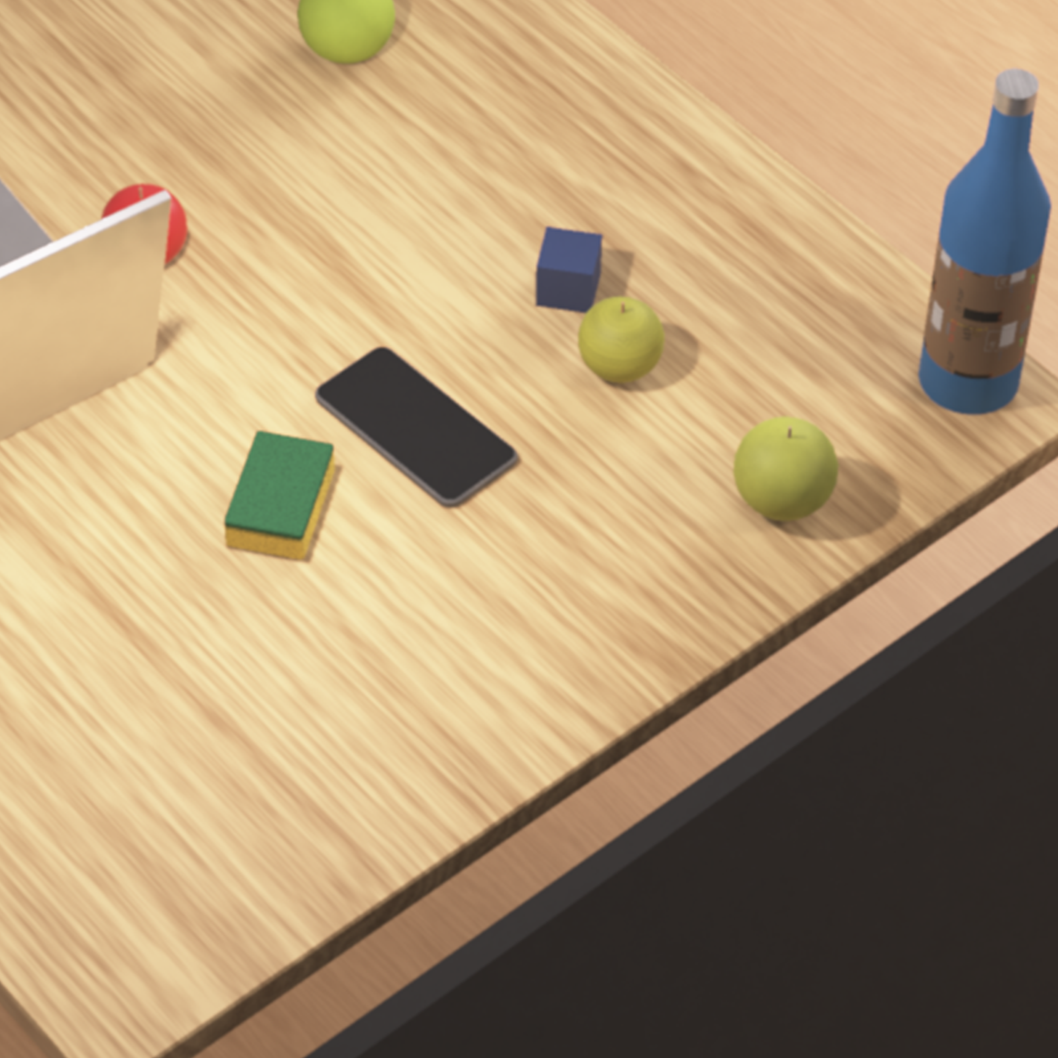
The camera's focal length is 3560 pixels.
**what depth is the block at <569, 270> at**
2.67 meters.

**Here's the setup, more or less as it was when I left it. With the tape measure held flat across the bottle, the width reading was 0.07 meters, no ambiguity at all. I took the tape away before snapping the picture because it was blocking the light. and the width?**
It's 0.07 meters.

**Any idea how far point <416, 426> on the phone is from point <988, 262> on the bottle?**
0.41 meters

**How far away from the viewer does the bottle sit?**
2.4 meters.

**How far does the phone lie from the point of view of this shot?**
2.49 meters.

